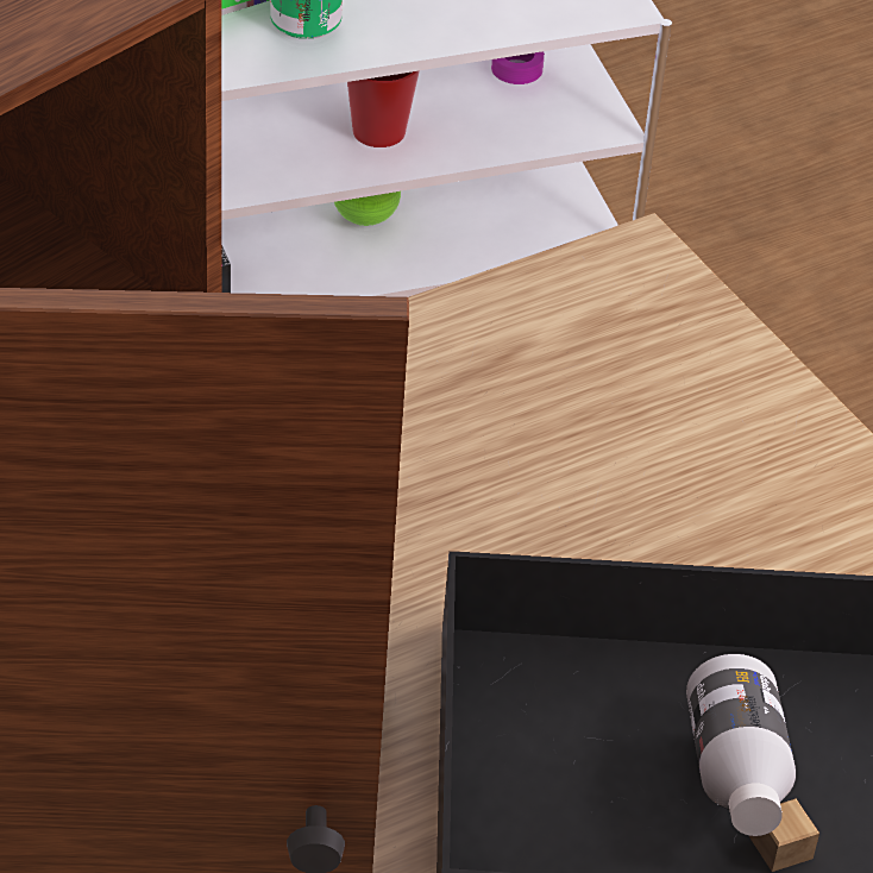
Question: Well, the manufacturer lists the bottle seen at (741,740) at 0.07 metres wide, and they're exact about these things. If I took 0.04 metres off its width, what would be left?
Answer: 0.03 metres

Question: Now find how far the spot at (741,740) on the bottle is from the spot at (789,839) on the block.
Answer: 0.09 metres

